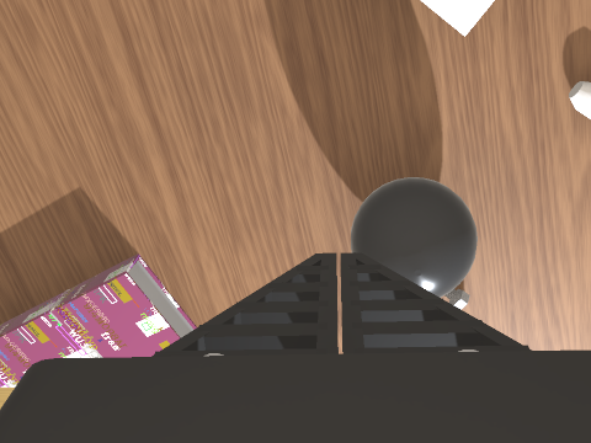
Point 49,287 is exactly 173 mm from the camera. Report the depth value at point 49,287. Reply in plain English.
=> Based on your figure, 173 mm.
